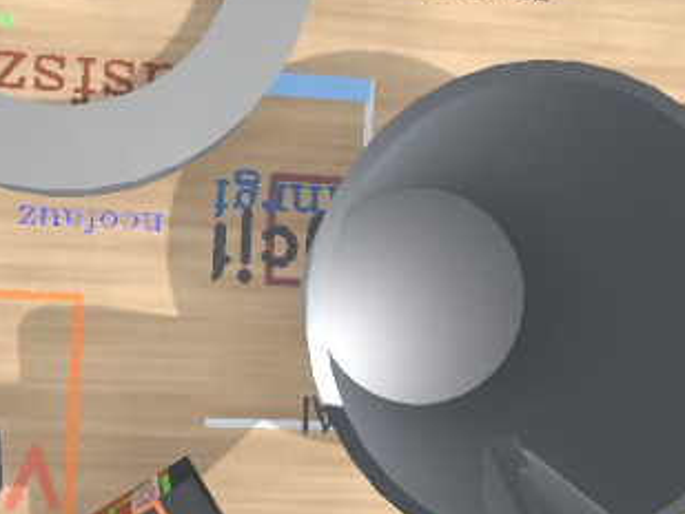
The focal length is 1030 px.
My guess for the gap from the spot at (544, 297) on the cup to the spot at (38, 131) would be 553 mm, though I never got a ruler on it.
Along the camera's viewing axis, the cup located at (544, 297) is 251 mm out.
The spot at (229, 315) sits 250 mm from the camera.
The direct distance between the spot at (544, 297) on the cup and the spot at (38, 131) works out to 125 mm.
